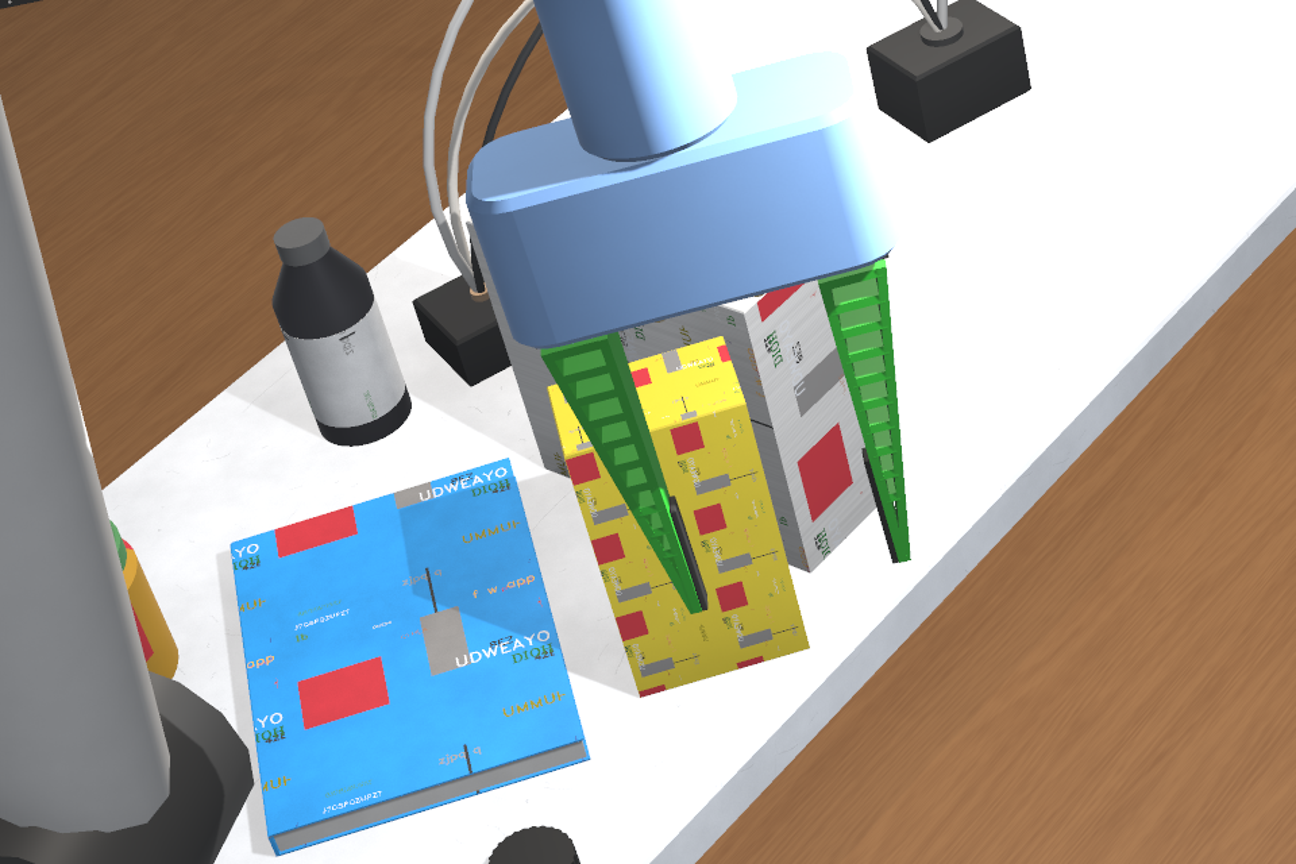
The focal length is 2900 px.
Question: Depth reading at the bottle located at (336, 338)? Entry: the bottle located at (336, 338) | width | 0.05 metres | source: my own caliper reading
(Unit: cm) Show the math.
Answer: Actual span = 5.0 cm, as given
Edge pixels: (287, 347), (380, 314)
Span in the image = √((380 - 287)² + (347 - 314)²) = 99 px
Distance = focal length · actual span / span in the image = 2900 · 5.0 / 99 = 146.5 cm
